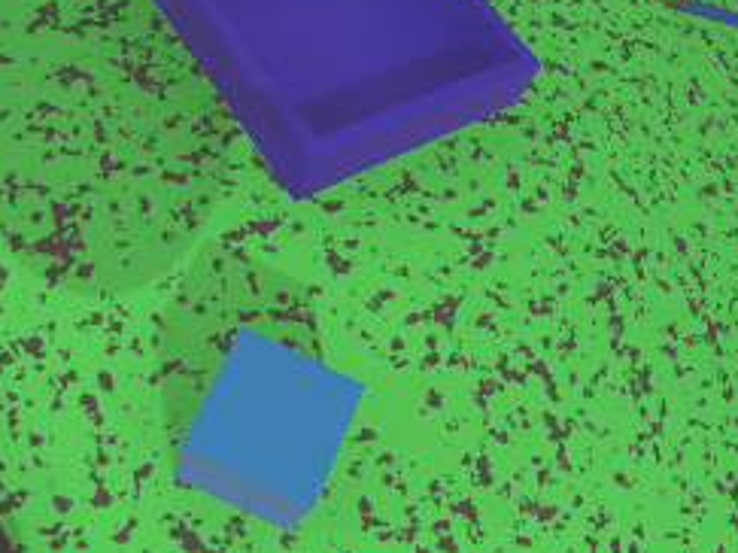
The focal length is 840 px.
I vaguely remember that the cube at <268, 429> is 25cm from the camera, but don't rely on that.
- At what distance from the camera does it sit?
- That's 19.9cm.
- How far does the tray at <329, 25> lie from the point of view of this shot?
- It's 30.4cm away.
